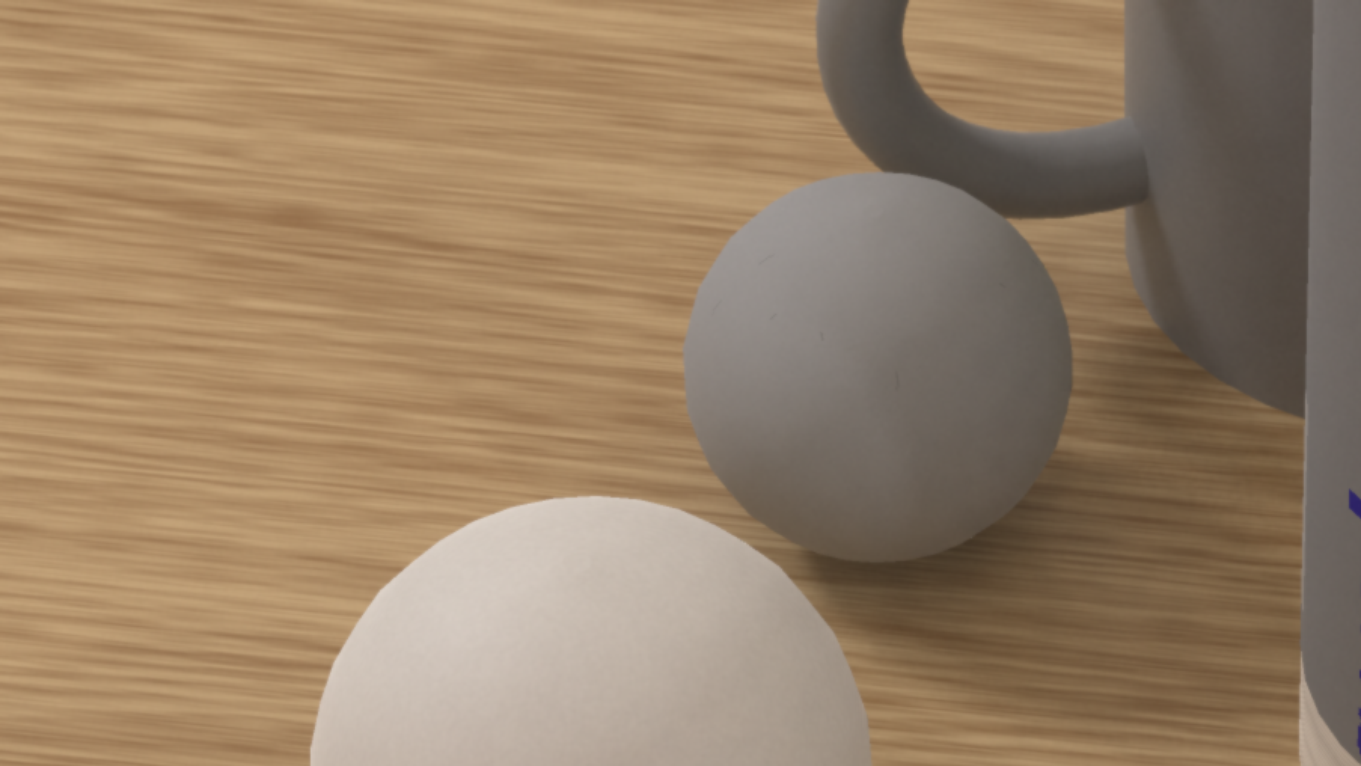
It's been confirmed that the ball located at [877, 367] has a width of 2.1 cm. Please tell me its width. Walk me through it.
Real size ≈ 2.1 cm (given)
So the width is 2.1 cm.
